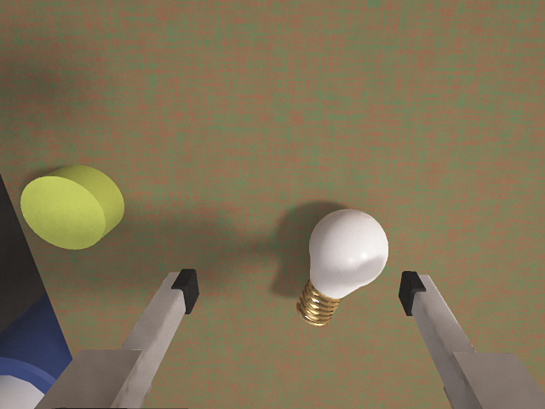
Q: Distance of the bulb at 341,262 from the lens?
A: It's roughly 17.3 cm from the lens.
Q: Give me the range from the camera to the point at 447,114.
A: 18.1 cm, roughly.
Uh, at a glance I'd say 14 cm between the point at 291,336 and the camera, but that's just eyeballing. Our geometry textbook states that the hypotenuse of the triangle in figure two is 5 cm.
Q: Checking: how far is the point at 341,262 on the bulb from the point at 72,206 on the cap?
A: My estimate is 16.1 cm.
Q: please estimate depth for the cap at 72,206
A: Close to 20.1 cm.
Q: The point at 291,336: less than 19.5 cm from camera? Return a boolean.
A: false
